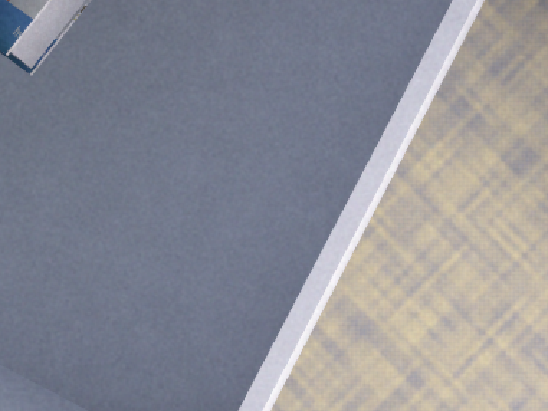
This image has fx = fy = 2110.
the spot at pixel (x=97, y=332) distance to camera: 91.6 cm
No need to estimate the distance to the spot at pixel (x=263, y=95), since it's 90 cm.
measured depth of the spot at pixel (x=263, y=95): 90 cm
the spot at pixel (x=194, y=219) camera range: 89.8 cm
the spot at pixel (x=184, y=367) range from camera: 89.5 cm
